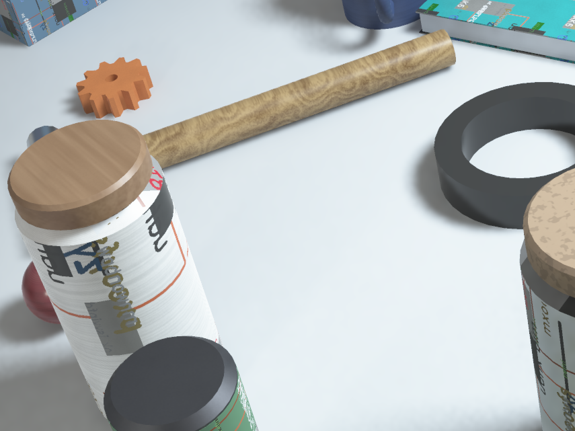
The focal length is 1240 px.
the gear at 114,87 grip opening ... 52 mm
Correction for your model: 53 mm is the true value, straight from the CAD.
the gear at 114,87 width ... 53 mm
